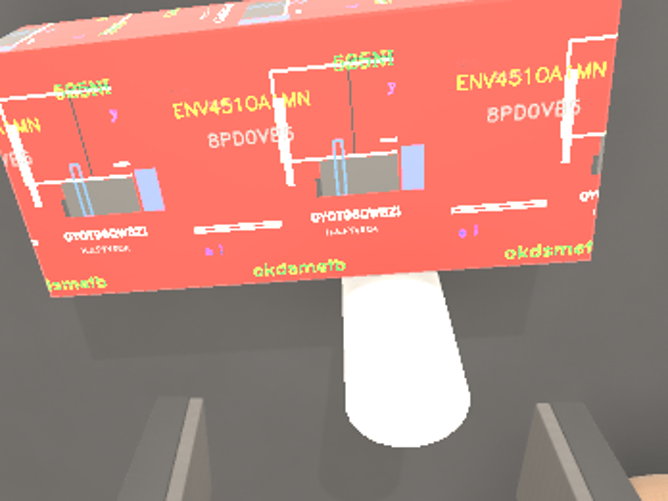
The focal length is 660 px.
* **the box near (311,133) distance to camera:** 0.164 metres
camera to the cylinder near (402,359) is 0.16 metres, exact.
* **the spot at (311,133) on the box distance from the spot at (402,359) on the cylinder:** 0.059 metres
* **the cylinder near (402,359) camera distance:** 0.16 metres
